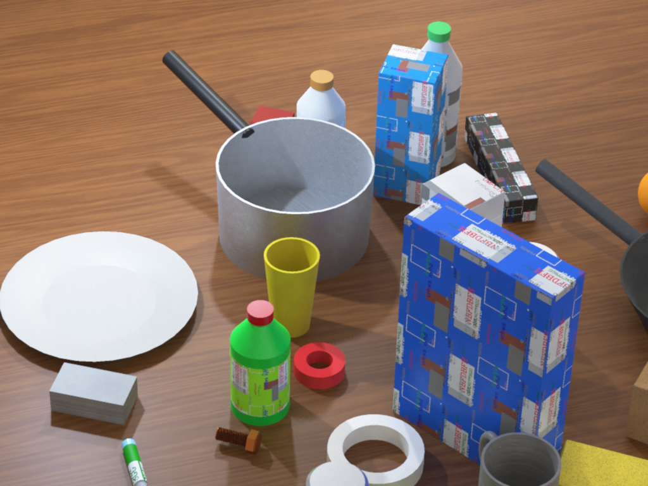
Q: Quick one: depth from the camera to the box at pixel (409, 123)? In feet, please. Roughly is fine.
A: 9 ft.
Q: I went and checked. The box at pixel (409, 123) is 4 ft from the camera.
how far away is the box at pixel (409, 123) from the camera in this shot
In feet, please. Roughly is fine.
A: 4 ft.
